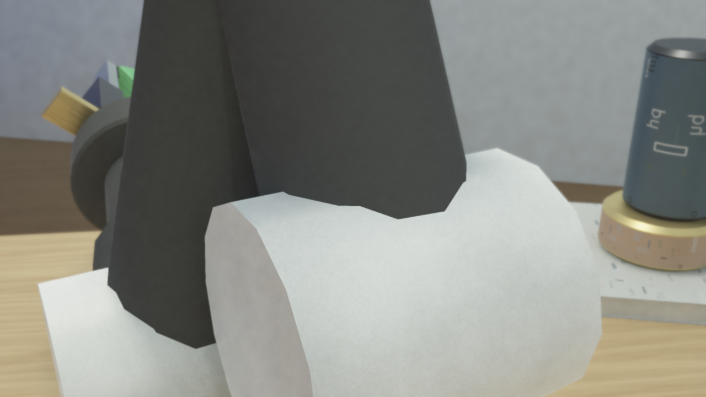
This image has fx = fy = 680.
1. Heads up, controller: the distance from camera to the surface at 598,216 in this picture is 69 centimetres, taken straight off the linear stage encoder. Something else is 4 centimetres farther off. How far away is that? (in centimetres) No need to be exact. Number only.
73
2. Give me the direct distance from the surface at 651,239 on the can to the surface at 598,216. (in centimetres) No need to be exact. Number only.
12
